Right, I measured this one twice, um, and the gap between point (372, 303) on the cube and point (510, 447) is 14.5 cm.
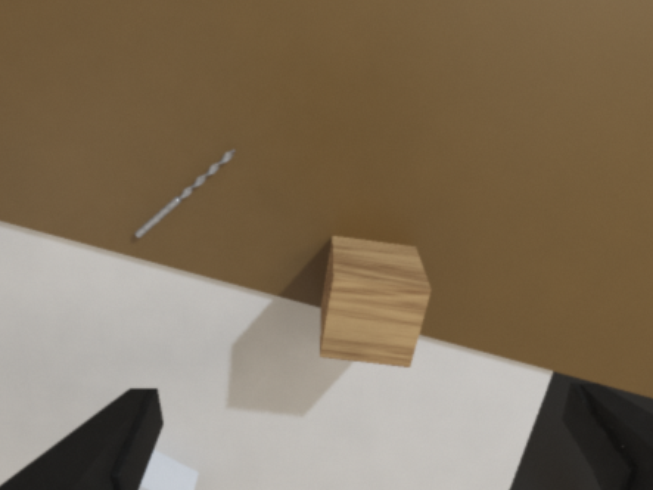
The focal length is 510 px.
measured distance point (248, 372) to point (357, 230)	9.2 cm
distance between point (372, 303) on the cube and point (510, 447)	14.5 cm
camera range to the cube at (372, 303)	18.9 cm
